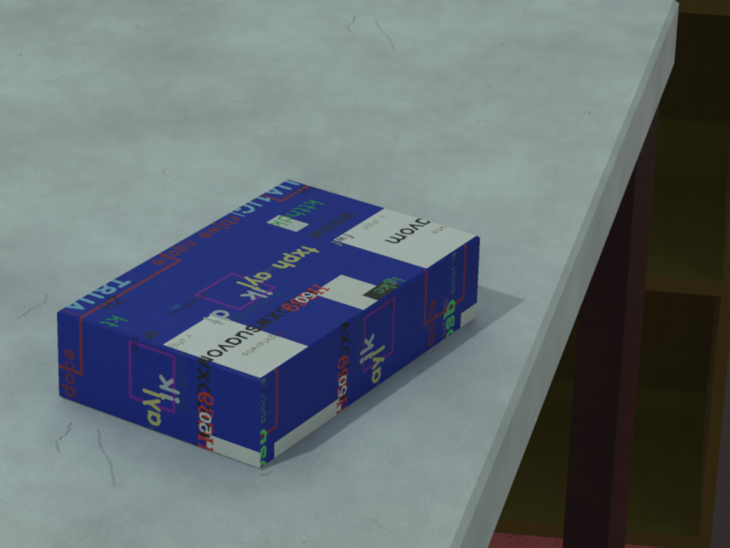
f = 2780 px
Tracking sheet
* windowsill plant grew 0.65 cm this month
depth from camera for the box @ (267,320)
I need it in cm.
I'd say 78.8 cm.
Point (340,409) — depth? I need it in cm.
Around 79.8 cm.
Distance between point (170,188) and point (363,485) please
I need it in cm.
About 20.6 cm, straight-line.
